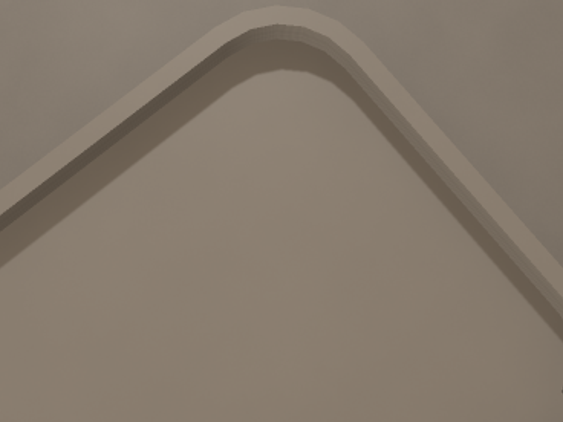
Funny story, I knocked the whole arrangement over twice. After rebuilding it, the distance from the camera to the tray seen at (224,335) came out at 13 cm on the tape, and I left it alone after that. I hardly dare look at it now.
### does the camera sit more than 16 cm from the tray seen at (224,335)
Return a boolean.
false

